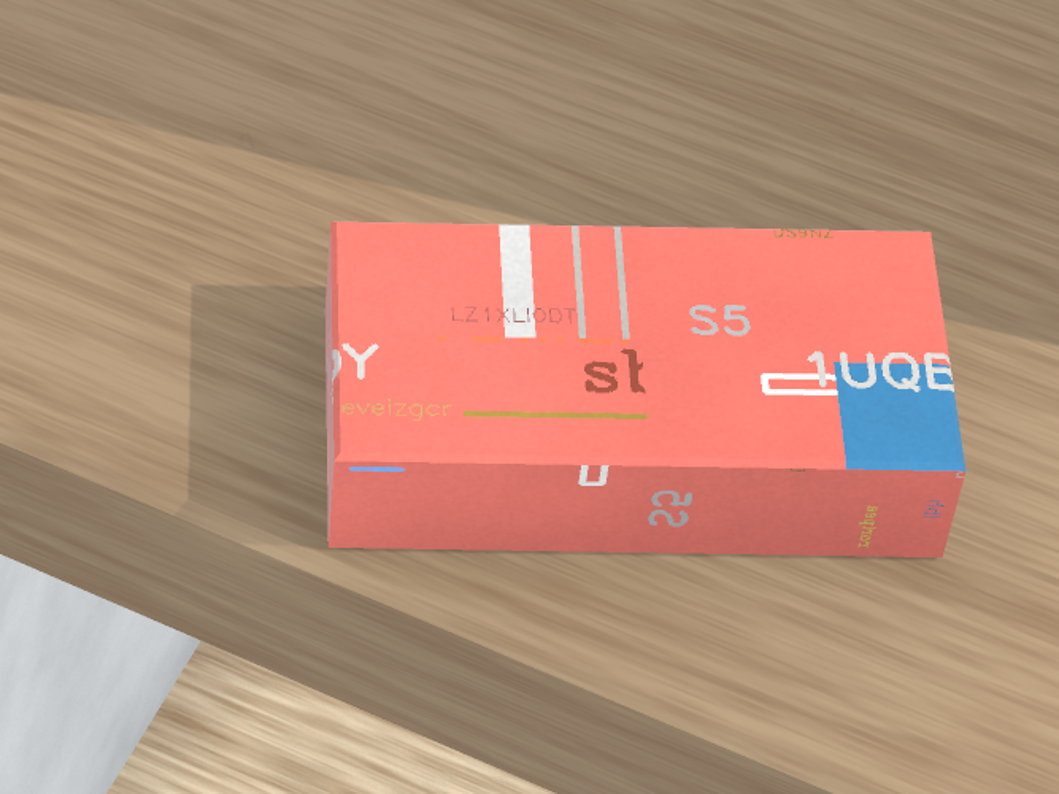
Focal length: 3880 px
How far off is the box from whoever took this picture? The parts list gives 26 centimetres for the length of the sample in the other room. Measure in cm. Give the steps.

Real size ≈ 8.1 cm
Edge pixels: (326, 384), (953, 394)
Apparent size = √((953 − 326)² + (394 − 384)²) = 627 px
Depth = focal length × real size / apparent size = 3880 × 8.1 / 627 = 50.1 cm
